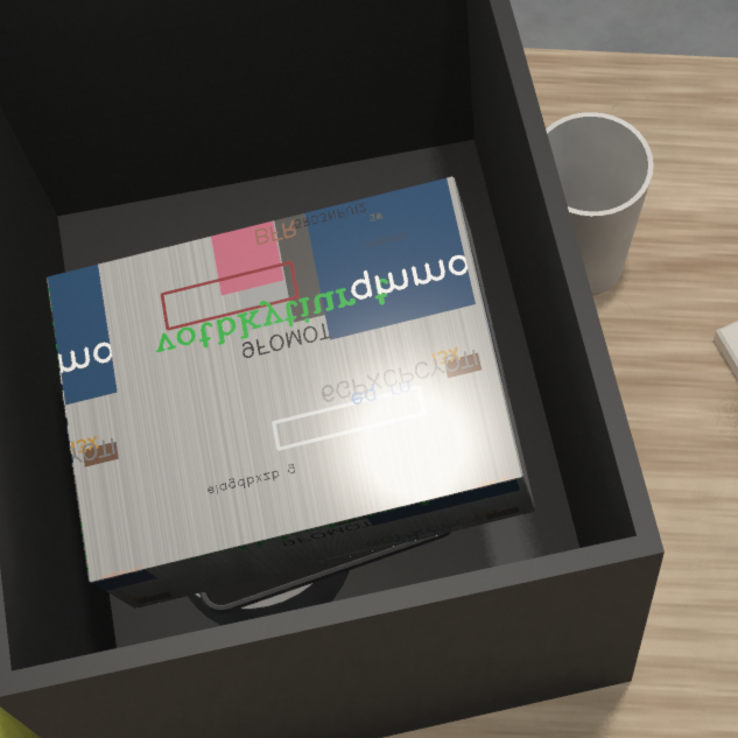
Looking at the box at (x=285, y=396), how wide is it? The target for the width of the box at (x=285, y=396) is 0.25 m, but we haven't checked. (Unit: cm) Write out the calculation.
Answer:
Distance from the camera ≈ 73.0 cm
Opposite edges: (70, 447), (495, 343)
Size in the image = √((495 − 70)² + (447 − 343)²) = 438 px
Focal length ≈ 1480 px
Real size = distance from the camera × size in the image / focal length = 73.0 × 438 / 1480 = 21.6 cm
